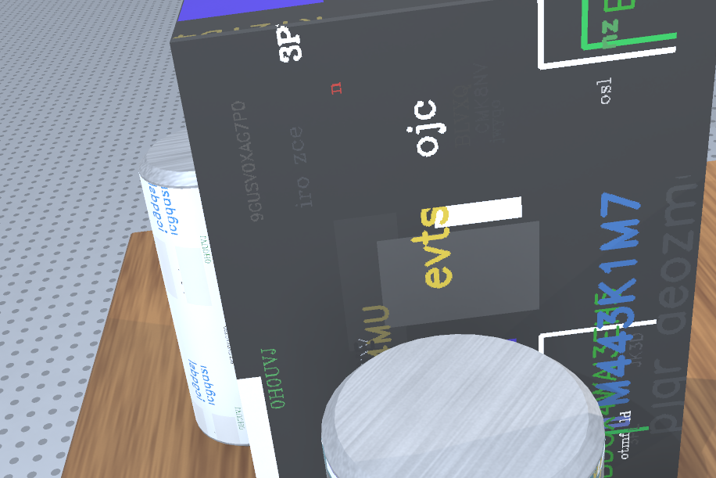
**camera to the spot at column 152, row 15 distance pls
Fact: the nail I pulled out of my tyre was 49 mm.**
3923 mm

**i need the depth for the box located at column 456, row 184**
278 mm

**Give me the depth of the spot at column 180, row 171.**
334 mm

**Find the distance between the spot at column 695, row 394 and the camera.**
404 mm

